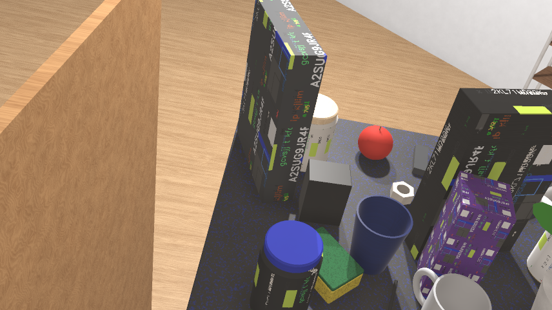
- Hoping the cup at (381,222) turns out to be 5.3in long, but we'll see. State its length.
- ~4.3in
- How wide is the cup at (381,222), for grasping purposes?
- ~3in
